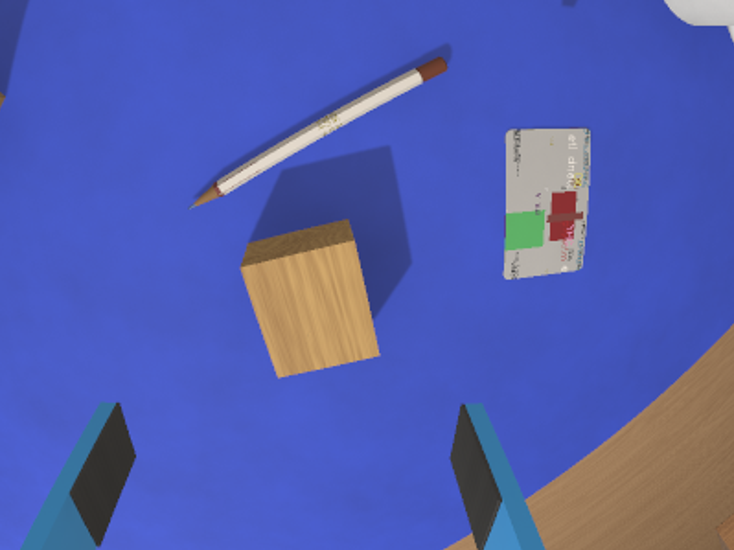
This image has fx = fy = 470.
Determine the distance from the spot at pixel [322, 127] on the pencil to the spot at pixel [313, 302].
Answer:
~8.3 centimeters
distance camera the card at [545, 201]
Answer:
~25.2 centimeters
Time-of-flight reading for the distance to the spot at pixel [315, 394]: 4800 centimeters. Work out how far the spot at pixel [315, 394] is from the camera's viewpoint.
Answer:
I think there's been a mix-up: it looks like 28.5 centimeters, not 4800 centimeters.
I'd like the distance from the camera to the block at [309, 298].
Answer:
~22.1 centimeters
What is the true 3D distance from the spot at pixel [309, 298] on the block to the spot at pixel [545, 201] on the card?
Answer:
~14.1 centimeters
